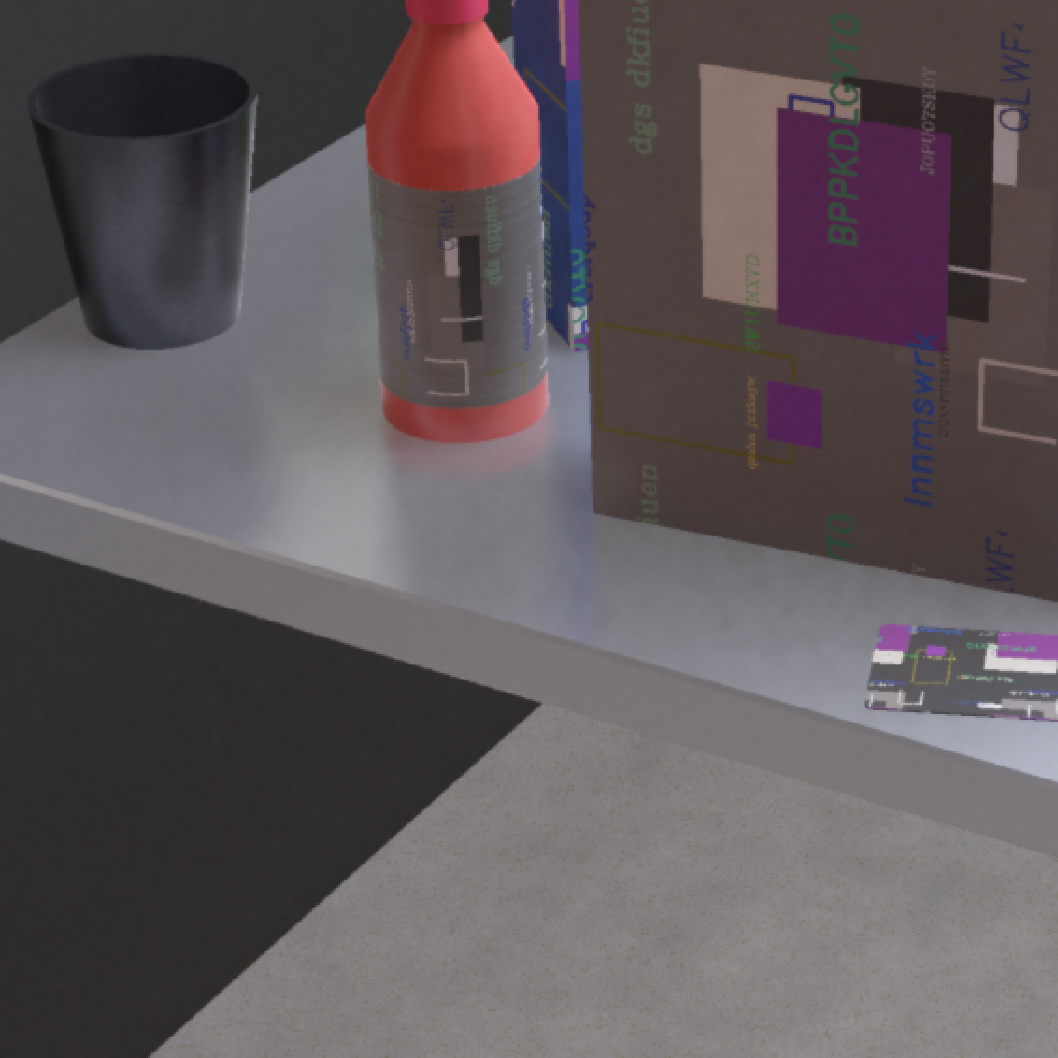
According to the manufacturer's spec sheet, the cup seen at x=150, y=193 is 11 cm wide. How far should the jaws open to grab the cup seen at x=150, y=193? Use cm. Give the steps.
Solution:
Real size = 11.0 cm (as stated)
So the width is 11.0 cm.
